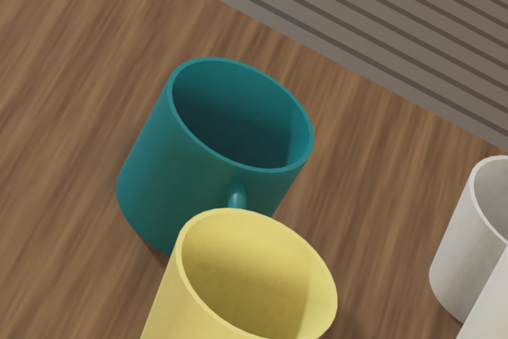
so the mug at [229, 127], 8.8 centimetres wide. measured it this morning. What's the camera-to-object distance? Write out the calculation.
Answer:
Real span = 8.8 cm (given)
Edges: (146, 121), (279, 203)
Apparent span = sqrt((279 - 146)^2 + (203 - 121)^2) = 156 px
Focal length: about 1700 px
Depth = focal length * real span / apparent span = 1700 * 8.8 / 156 = 95.9 cm
